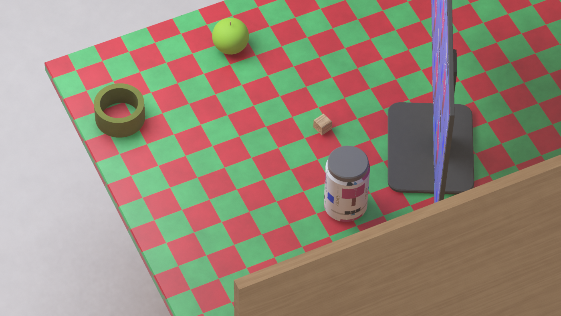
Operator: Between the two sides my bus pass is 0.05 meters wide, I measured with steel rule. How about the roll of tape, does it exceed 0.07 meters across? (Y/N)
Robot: Y
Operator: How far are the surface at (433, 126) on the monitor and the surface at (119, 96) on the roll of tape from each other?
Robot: 0.65 meters
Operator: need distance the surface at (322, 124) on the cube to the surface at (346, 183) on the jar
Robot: 0.24 meters
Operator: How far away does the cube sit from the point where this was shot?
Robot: 4.16 meters
